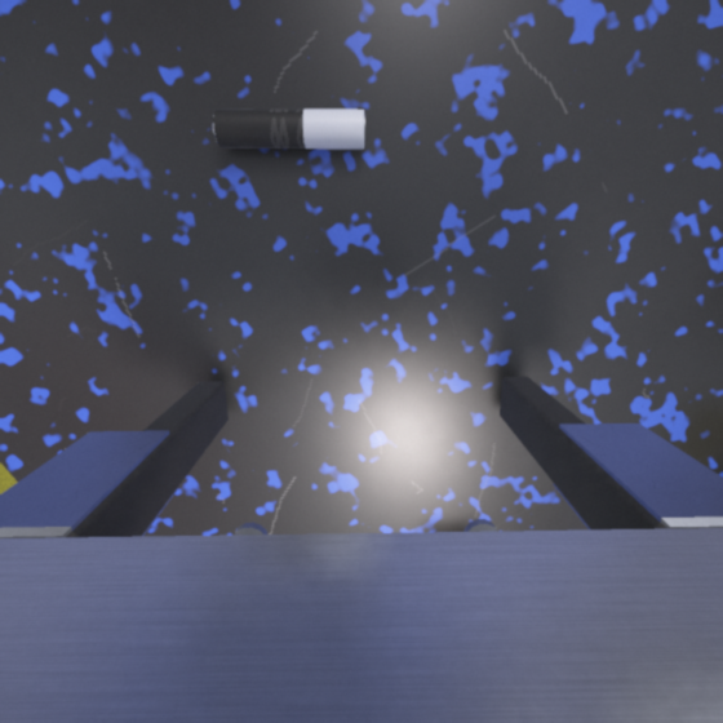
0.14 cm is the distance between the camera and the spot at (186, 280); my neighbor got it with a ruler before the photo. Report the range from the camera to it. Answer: 0.14 cm can't be right. It looks like about 14.6 cm.
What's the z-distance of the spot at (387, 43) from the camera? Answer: 13 cm.
